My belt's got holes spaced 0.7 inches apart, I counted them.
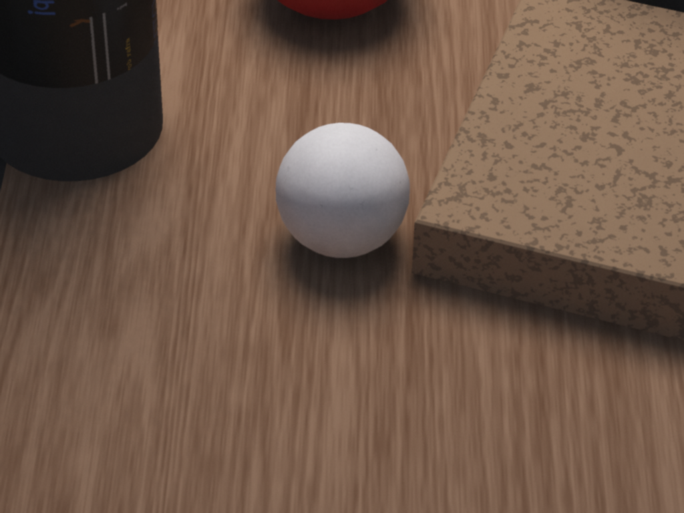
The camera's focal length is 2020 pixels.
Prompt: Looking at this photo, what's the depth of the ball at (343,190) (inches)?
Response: 24.5

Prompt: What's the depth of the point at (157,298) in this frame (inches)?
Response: 25.1

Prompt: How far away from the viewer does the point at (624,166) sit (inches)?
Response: 25.6

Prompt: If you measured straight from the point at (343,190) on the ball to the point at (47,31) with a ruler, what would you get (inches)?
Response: 4.2

